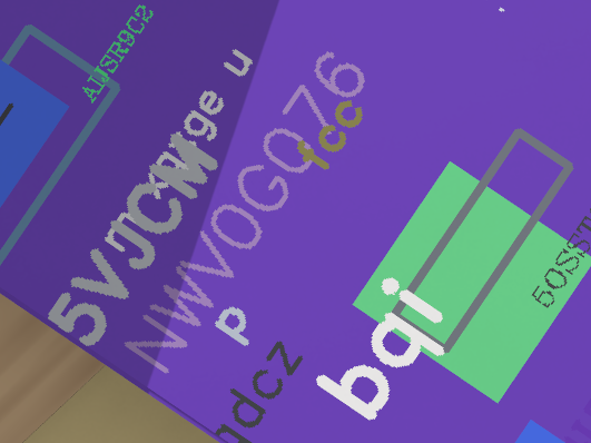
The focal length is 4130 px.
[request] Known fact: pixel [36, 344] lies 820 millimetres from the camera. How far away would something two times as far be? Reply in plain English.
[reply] That comes to 1640 millimetres.
